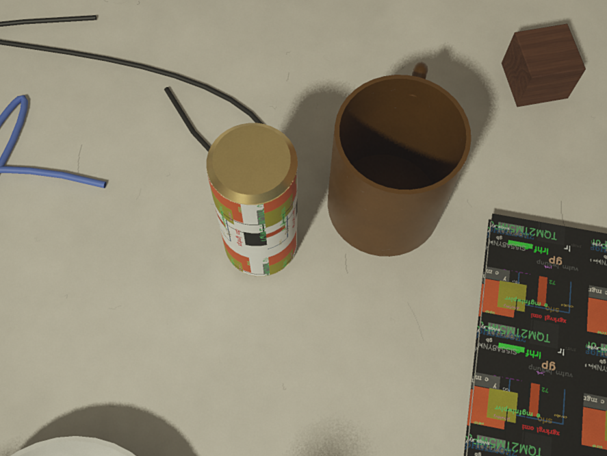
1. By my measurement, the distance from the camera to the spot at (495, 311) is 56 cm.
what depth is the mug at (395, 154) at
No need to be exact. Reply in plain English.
The mug at (395, 154) is at a depth of 62 cm.
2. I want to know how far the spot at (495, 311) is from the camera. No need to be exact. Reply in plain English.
In camera coordinates, the spot at (495, 311) has a depth of 56 cm.
